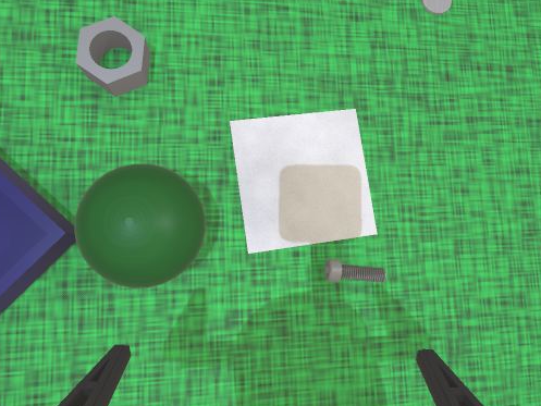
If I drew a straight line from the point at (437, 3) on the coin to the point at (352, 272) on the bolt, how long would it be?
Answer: 7 inches
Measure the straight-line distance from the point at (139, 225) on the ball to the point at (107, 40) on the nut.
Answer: 4.6 inches
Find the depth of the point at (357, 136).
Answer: 8.7 inches
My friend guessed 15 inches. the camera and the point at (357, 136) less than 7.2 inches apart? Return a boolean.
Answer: False
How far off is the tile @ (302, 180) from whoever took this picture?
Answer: 8.4 inches
